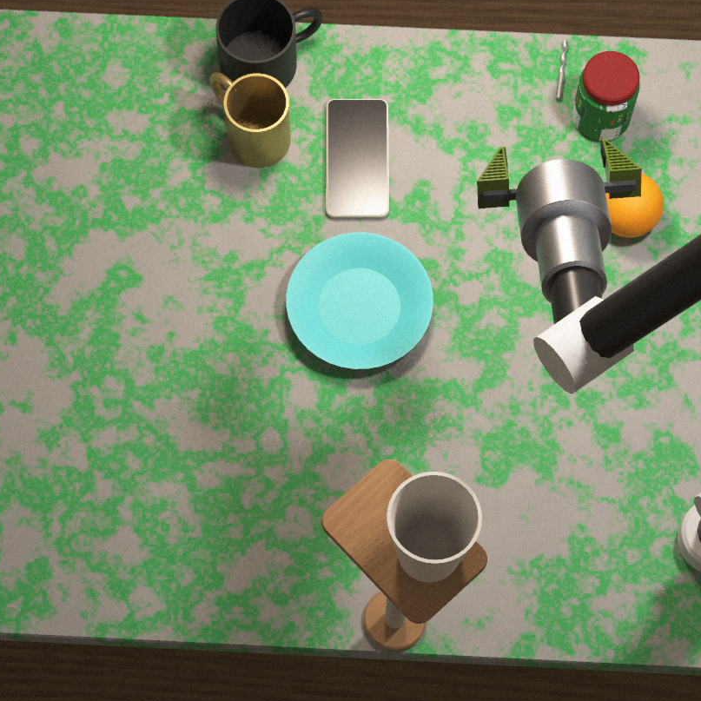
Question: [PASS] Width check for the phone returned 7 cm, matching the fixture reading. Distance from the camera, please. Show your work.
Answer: Real size ~ 7.0 cm (given)
Edge pixels: (326, 158), (388, 158)
Apparent size = 388 - 326 = 62 px
Focal length ~ 2130 px
Depth = focal length * real size / apparent size = 2130 * 7.0 / 62 = 240.5 cm
